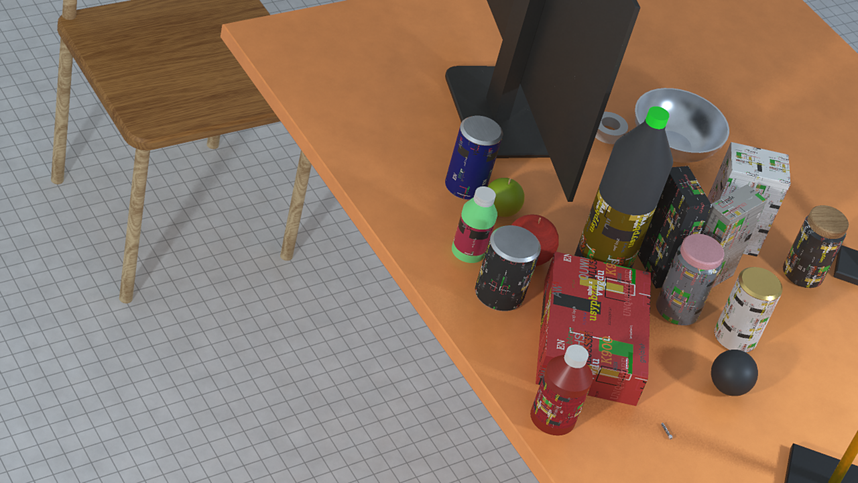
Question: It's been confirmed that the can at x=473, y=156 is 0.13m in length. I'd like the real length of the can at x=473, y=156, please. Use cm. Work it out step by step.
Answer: Actual size = 13.0 cm (given)
So the length is 13.0 cm.
